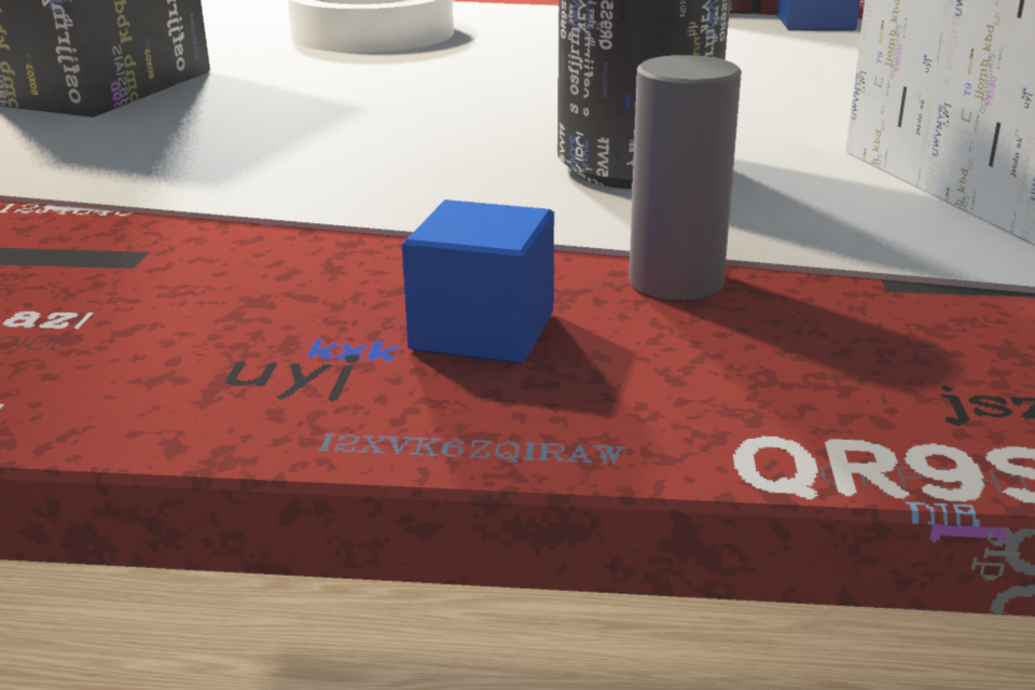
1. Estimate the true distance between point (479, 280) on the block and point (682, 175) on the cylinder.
7.1 cm
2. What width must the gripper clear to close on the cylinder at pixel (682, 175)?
2.9 cm
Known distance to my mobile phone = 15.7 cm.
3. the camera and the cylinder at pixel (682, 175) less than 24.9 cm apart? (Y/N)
N
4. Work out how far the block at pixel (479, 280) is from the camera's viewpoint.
30.3 cm
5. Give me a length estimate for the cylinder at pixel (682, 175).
7.2 cm
